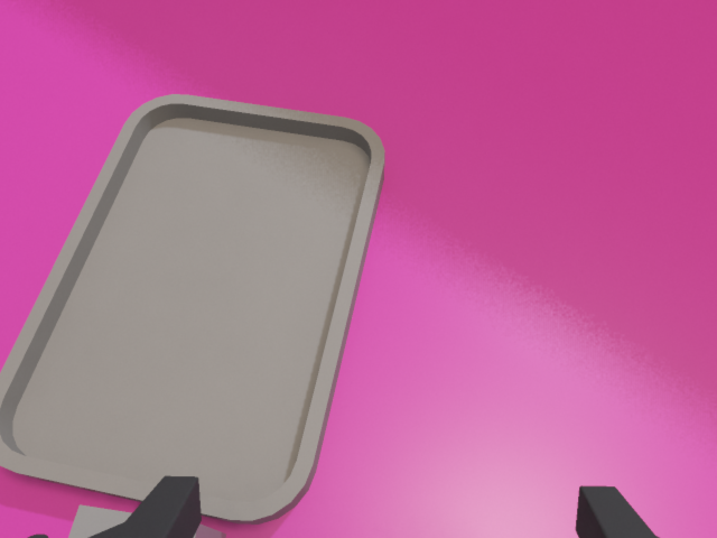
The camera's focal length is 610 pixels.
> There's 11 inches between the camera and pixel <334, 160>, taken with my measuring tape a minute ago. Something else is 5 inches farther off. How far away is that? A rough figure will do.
16 inches
